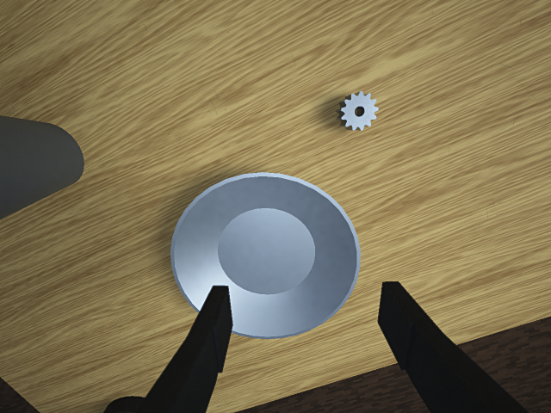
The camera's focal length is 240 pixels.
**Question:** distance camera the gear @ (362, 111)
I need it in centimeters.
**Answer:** about 17.9 cm

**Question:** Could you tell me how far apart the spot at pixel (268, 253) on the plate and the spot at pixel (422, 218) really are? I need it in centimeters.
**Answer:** about 14.2 cm

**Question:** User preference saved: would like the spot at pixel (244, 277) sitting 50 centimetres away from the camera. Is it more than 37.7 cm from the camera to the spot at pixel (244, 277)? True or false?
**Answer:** false

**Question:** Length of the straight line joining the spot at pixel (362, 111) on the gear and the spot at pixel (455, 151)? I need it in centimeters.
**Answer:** about 8.9 cm

